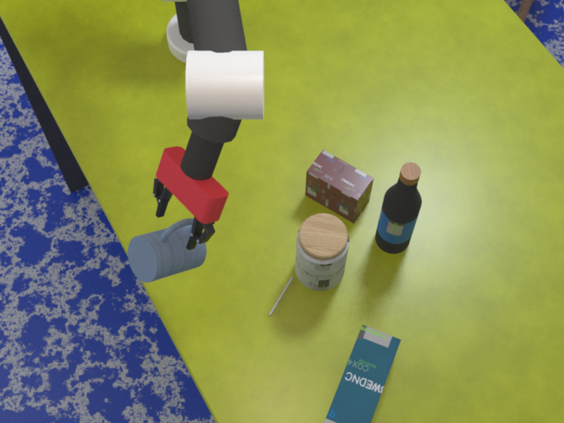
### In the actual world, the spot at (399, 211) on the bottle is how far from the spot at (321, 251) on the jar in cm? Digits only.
14

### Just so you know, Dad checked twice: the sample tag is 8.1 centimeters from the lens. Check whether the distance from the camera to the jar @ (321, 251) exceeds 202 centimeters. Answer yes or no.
no

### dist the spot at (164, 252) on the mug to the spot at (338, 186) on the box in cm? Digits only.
33

